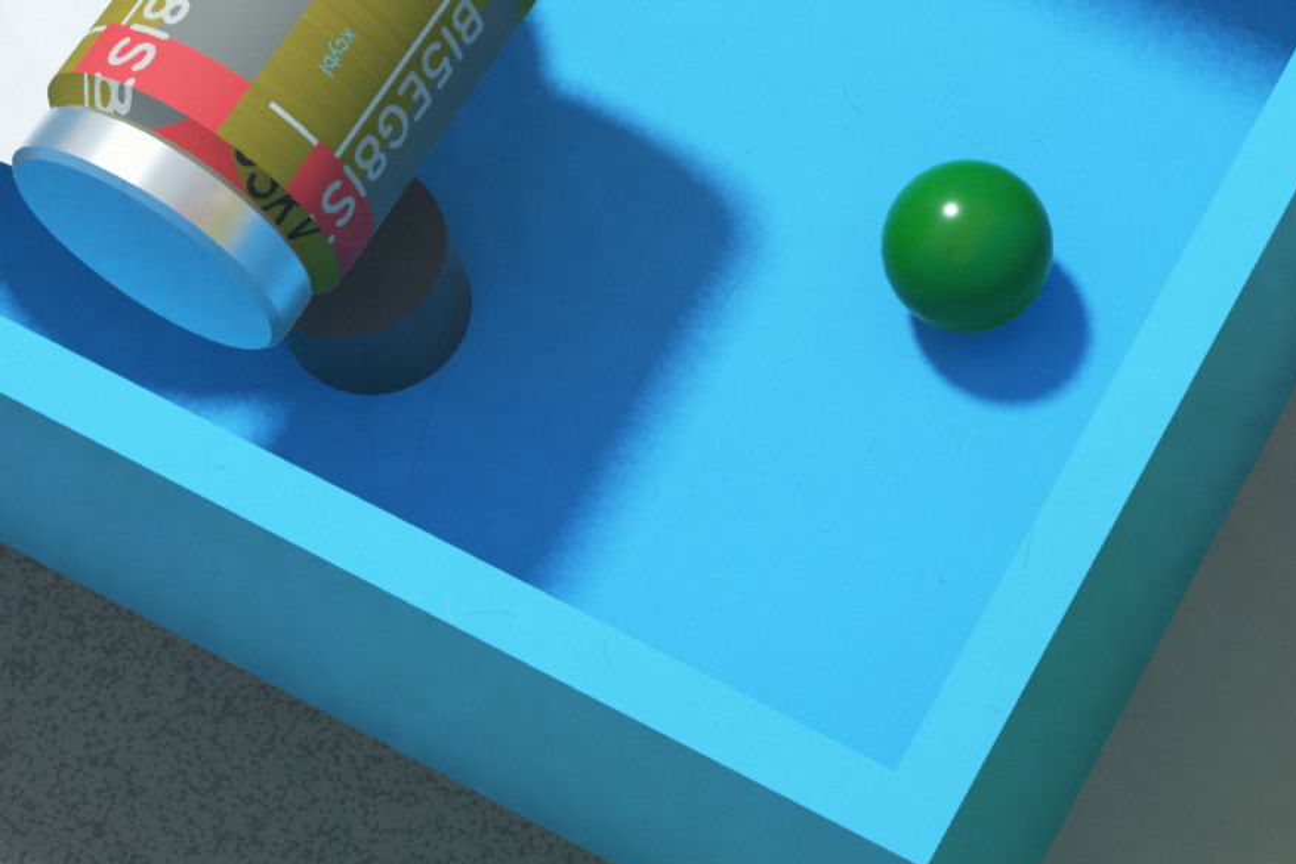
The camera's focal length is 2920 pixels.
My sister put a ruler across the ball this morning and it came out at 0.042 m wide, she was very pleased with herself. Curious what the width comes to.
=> 0.042 m
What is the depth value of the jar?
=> 0.619 m
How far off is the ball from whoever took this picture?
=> 0.707 m
